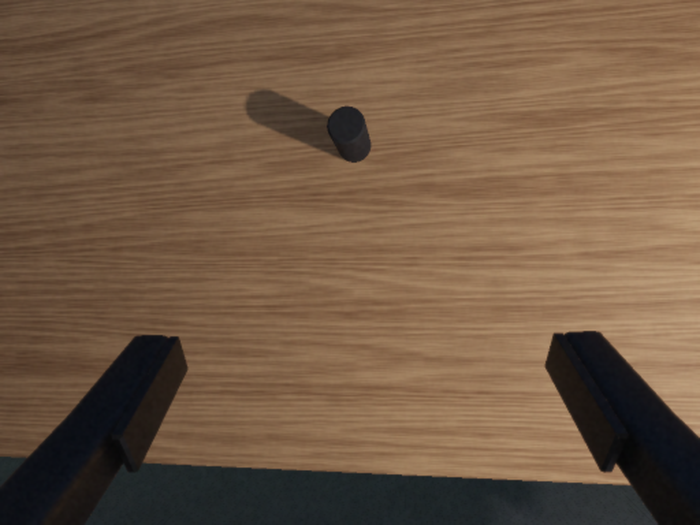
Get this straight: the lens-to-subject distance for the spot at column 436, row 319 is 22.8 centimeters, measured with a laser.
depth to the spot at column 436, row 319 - 22.8 centimeters
